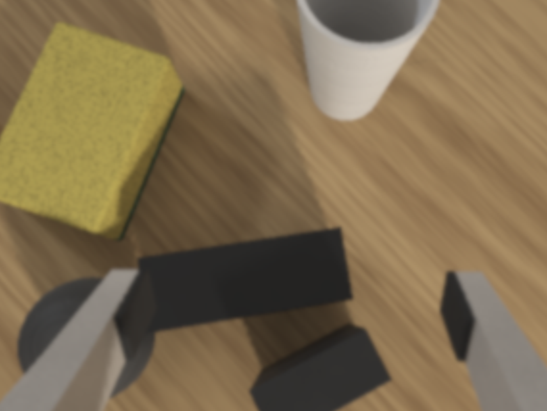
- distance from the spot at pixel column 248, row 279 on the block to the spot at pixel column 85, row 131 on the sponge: 12.8 cm
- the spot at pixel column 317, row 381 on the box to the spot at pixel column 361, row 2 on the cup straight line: 21 cm
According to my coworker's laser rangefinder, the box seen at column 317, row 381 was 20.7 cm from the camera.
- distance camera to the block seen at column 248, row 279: 24.2 cm
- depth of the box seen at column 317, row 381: 20.7 cm
